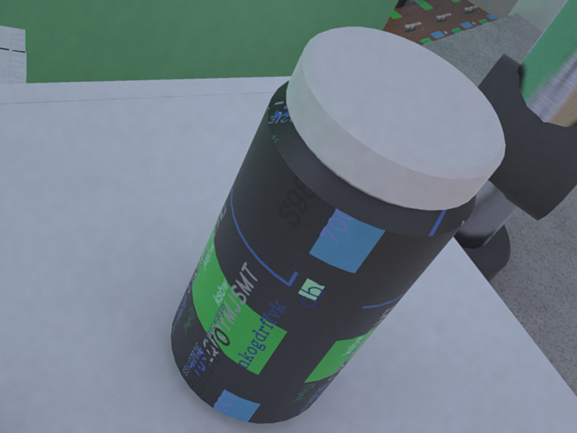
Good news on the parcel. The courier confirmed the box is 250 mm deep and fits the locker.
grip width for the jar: 58 mm.
